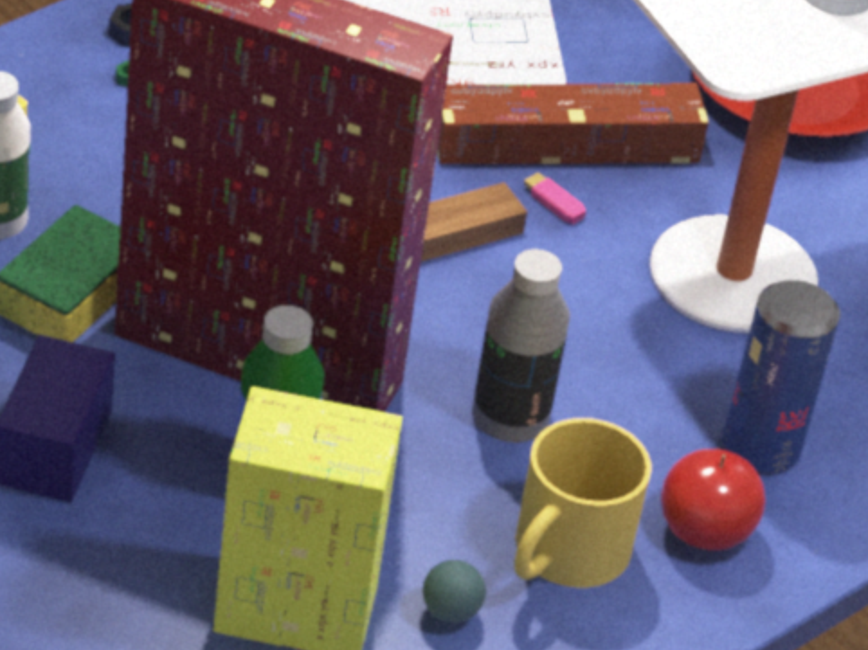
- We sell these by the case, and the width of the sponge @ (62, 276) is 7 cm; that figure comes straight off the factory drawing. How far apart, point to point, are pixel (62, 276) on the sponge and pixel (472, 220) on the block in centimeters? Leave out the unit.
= 31
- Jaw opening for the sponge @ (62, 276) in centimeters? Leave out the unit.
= 7
